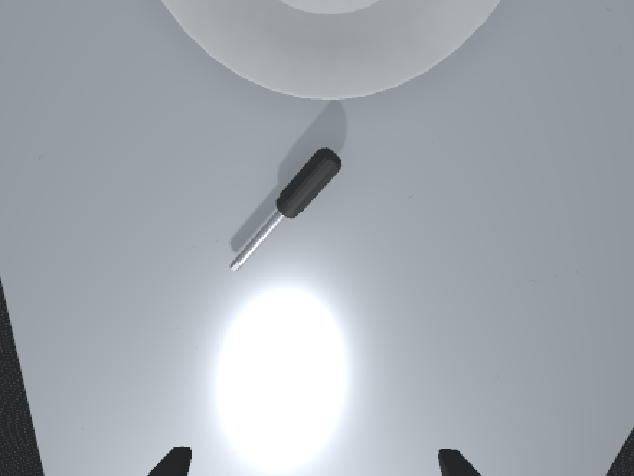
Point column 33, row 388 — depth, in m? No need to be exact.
0.45 meters
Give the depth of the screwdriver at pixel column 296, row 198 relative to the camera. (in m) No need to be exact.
0.34 meters
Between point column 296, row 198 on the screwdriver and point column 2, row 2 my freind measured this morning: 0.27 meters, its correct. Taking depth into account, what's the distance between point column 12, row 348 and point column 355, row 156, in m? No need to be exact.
1.37 meters
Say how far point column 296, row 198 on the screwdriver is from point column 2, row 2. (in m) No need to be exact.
0.27 meters
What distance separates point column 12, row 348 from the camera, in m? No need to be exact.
1.25 meters
